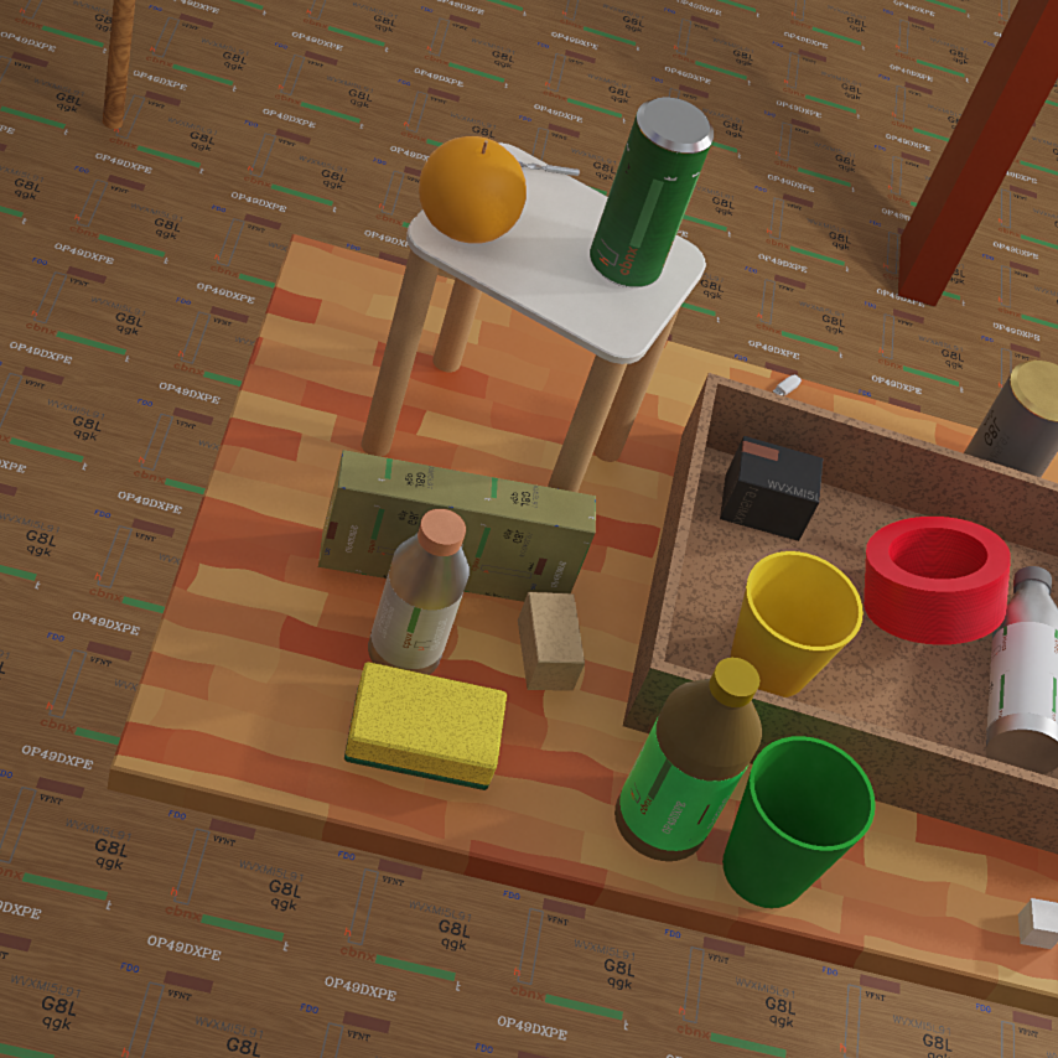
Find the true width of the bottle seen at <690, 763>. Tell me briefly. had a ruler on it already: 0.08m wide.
0.08m

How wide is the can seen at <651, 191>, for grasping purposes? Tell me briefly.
0.06m wide.

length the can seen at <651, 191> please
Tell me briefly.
0.17m end to end.

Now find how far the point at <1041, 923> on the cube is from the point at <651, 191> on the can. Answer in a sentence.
I get 0.7m.

